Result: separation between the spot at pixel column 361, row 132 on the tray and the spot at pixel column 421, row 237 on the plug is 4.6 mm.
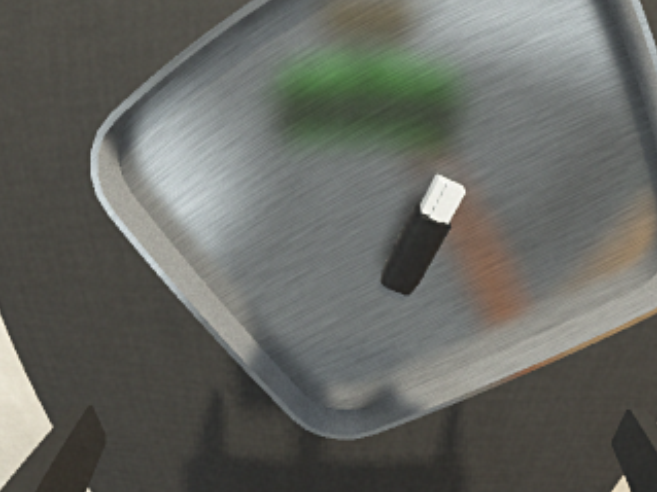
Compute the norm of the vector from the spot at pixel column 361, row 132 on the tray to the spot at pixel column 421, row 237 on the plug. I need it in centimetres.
That 4.6 mm doesn't fit this picture. I'd estimate 4.6 centimetres.
